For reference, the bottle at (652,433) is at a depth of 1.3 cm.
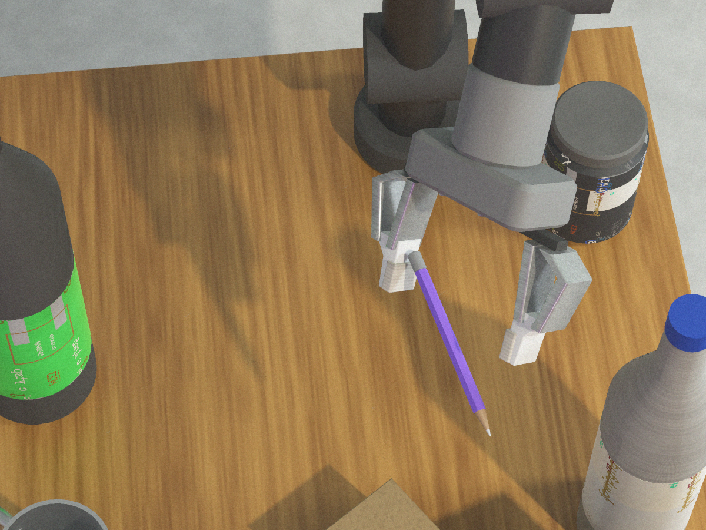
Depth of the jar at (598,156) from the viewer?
1.46 m or so.
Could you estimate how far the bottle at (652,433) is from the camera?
Roughly 1.26 m. The 1.3 cm figure must have the wrong number or unit.
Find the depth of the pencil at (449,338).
I'd estimate 1.26 m.
